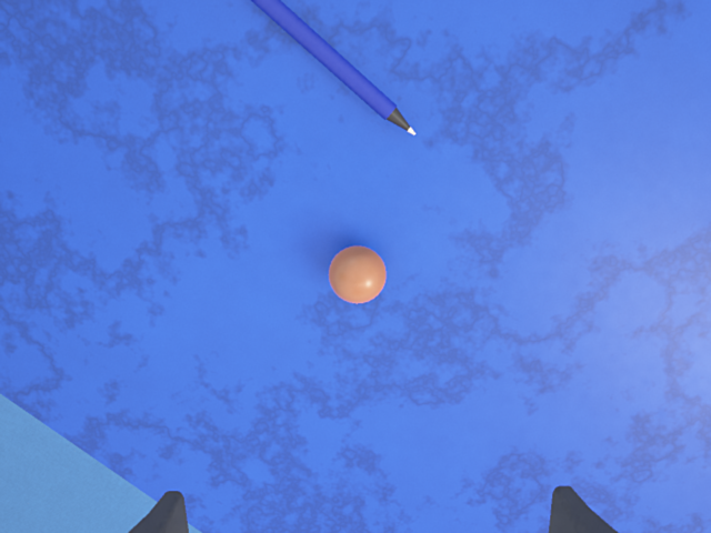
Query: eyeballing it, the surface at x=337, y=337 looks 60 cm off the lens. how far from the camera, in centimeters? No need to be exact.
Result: 26
